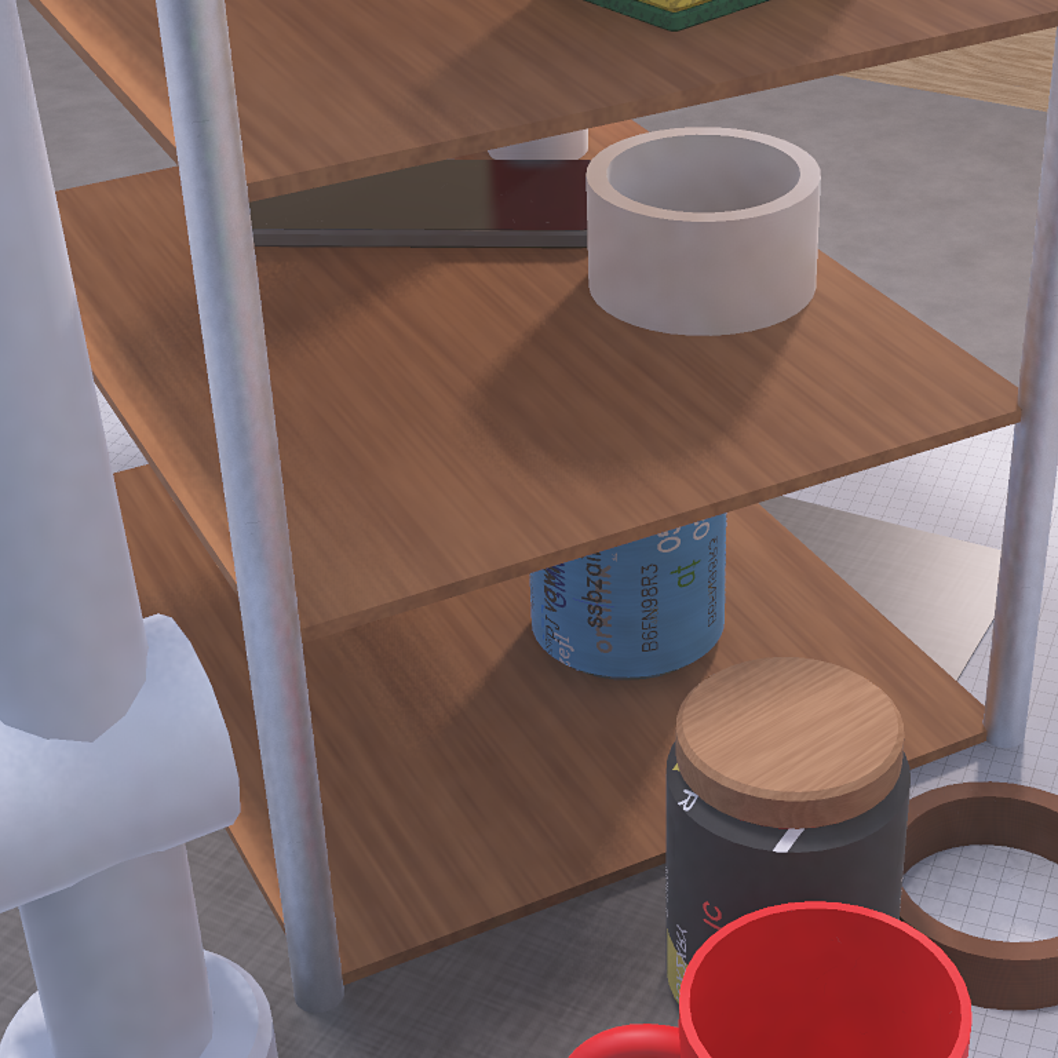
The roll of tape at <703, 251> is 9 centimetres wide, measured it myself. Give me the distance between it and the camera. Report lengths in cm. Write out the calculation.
Actual span = 9.0 cm, as given
Opposite edges: (587, 231), (817, 231)
Span in the image = 817 - 587 = 230 px
Focal length ≈ 2070 px
Depth = focal length × actual span / span in the image = 2070 × 9.0 / 230 = 81.0 cm
